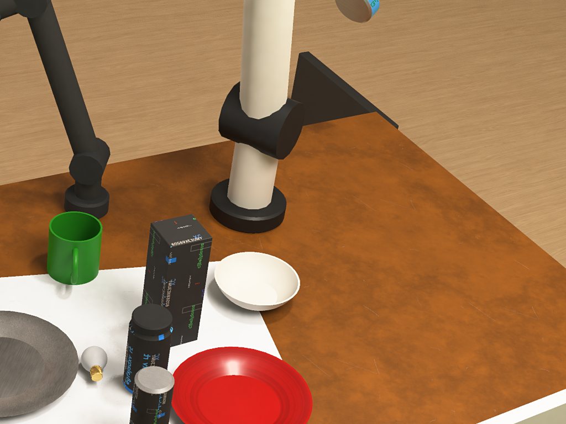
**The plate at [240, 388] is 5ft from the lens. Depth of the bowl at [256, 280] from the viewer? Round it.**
6ft

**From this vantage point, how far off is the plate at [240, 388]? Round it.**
5ft

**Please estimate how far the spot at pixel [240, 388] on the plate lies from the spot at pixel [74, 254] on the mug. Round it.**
1ft

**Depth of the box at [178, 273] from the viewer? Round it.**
5ft

